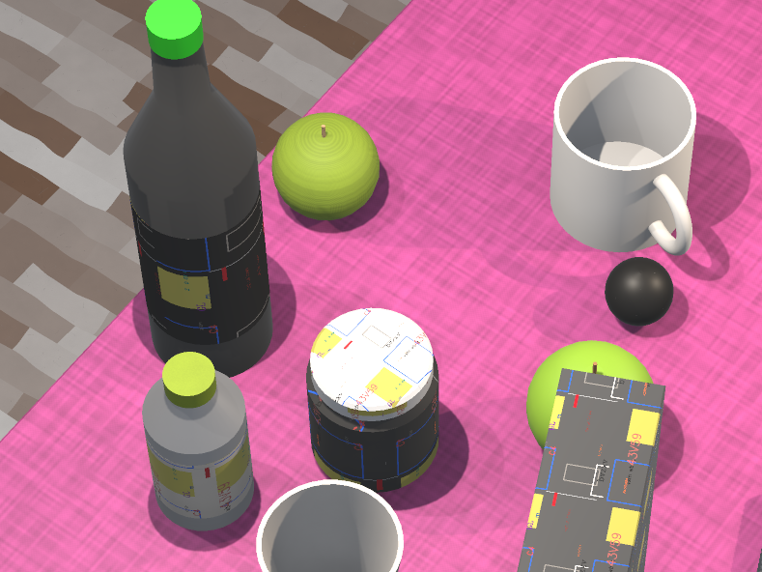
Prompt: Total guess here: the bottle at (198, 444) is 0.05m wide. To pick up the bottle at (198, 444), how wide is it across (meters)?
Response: 0.06

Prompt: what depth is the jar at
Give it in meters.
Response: 1.7

